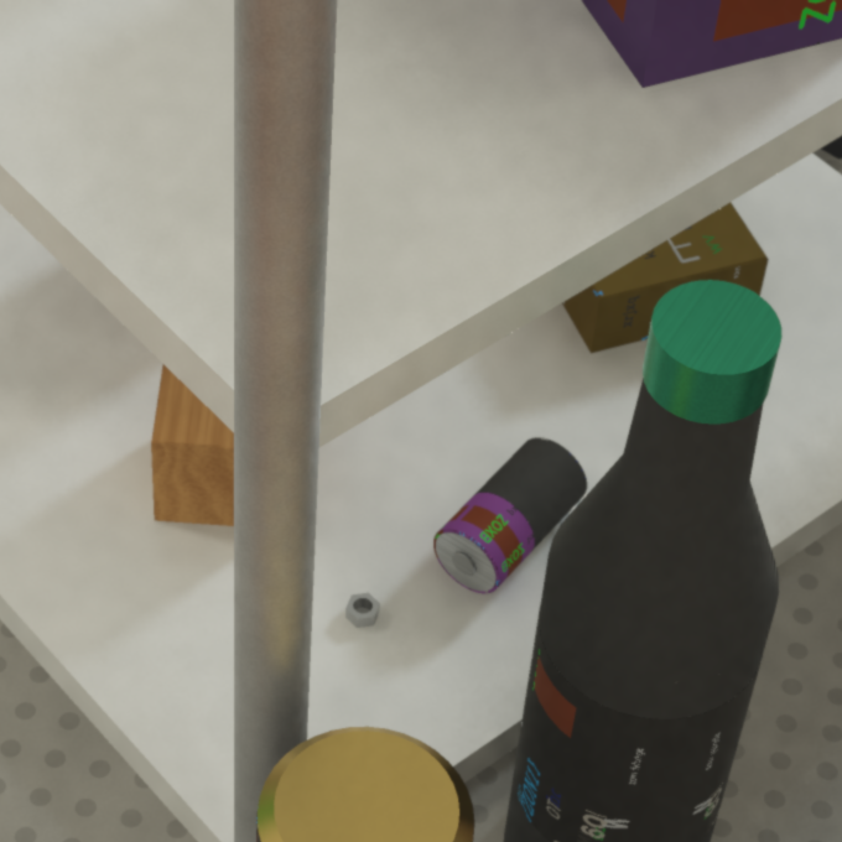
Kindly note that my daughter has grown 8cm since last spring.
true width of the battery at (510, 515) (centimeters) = 2.5
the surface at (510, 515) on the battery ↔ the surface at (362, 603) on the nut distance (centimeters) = 5.5
